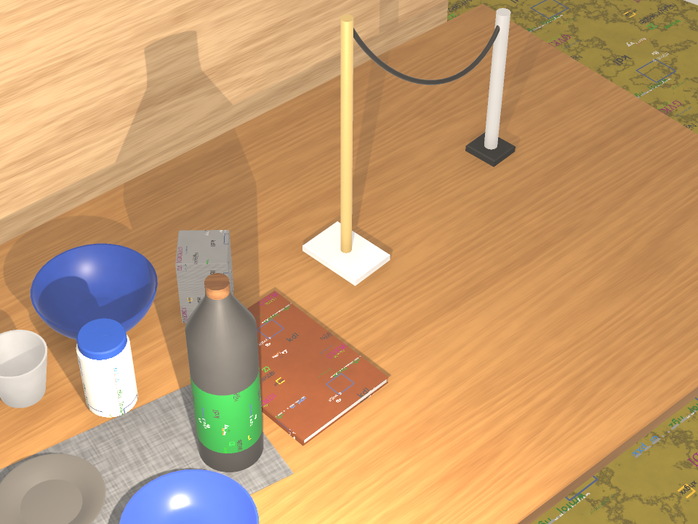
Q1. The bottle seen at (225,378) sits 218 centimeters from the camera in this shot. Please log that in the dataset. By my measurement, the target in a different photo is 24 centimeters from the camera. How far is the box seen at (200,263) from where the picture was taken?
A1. about 249 centimeters

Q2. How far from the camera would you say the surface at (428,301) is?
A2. about 264 centimeters

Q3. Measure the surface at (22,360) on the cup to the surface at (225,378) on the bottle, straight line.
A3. about 49 centimeters

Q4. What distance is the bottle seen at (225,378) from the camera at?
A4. 218 centimeters

